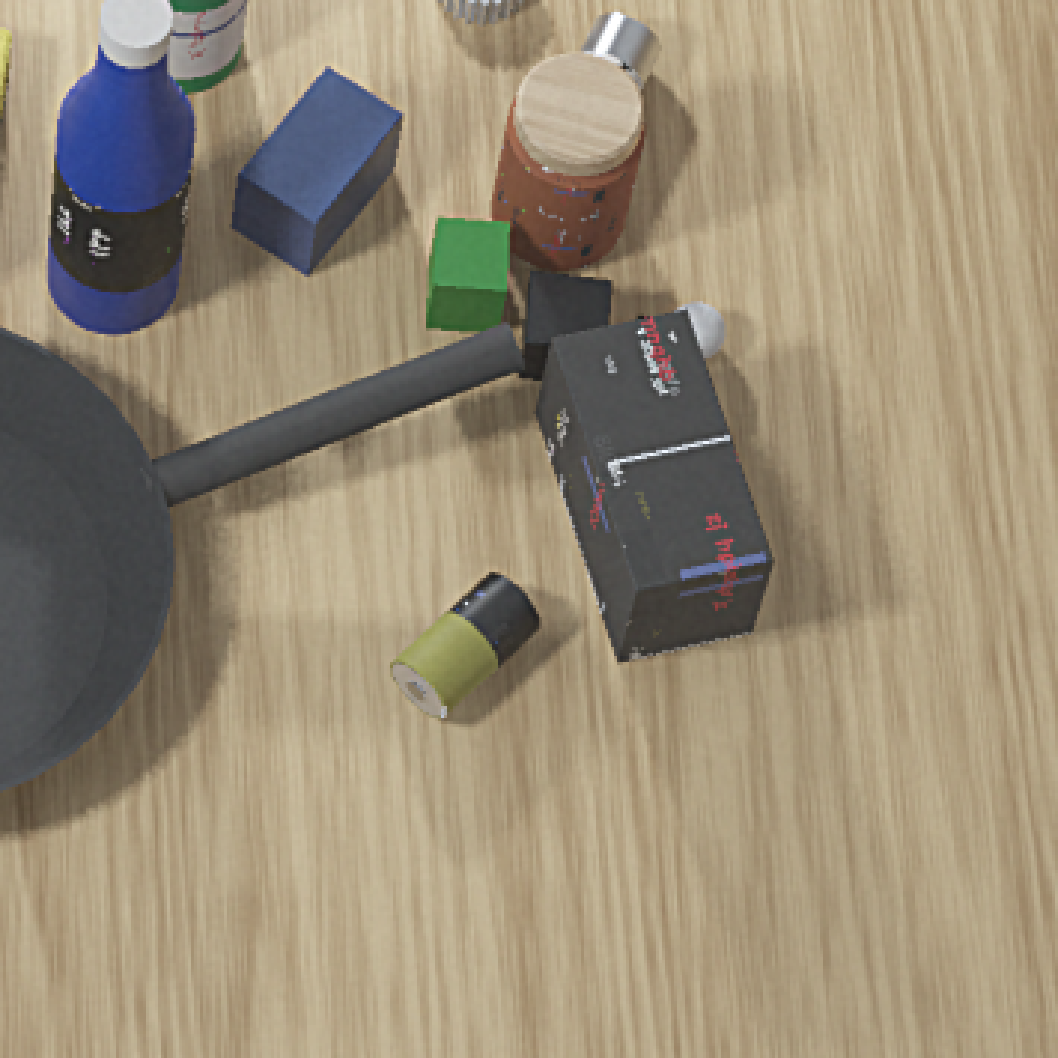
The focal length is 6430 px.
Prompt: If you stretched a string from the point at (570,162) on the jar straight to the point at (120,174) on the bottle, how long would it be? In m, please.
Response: 0.21 m.

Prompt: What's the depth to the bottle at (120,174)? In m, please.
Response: 2.75 m.

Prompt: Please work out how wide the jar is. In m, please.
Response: 0.06 m.

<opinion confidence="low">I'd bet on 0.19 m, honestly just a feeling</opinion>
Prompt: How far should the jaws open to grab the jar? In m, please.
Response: 0.06 m.

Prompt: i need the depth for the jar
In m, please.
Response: 2.81 m.

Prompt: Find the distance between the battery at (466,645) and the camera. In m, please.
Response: 2.77 m.

